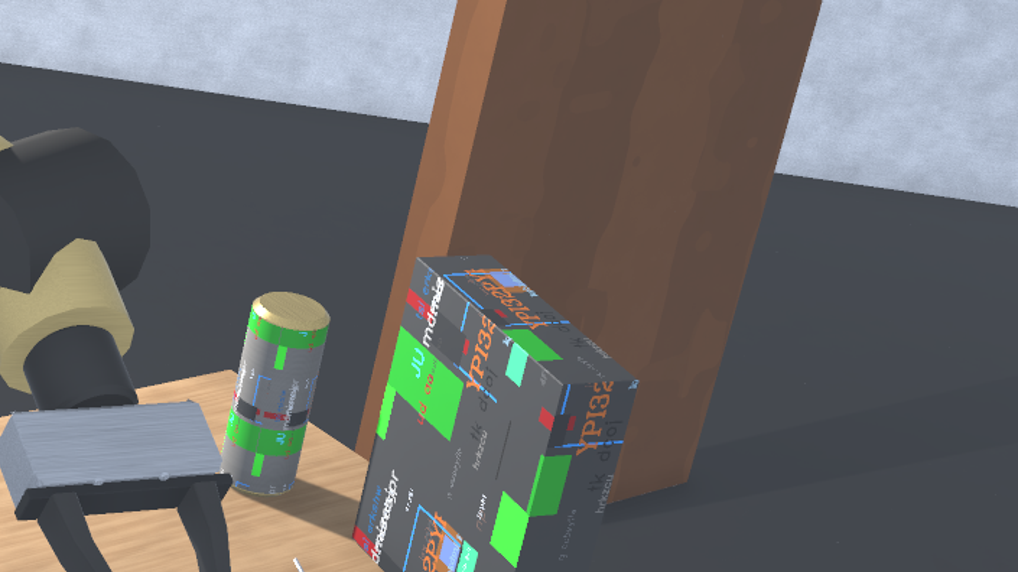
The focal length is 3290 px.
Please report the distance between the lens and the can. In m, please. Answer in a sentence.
The can sits about 2.2 metres away.
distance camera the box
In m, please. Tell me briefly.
About 2.06 metres from the camera.
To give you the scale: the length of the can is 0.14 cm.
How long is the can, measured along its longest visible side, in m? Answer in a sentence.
Roughly 0.14 metres. The 0.14 cm figure must have the wrong number or unit.
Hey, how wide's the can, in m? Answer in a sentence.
That'd be about 0.05 metres.
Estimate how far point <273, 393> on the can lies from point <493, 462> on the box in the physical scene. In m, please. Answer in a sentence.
I get 0.21 metres.
